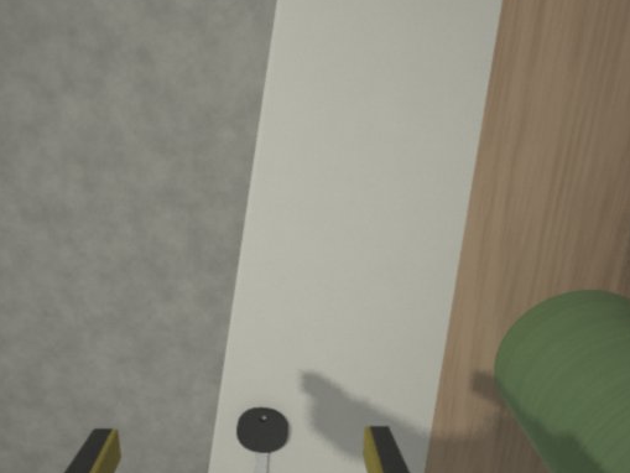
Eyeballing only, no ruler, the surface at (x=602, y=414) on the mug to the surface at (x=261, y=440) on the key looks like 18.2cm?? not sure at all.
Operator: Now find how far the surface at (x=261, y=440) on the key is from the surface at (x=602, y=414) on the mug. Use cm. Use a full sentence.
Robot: As the crow flies, the surface at (x=602, y=414) on the mug to the surface at (x=261, y=440) on the key is 15.6cm.
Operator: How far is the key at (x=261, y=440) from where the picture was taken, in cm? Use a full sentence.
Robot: The range from the camera to the key at (x=261, y=440) is 24.5cm.
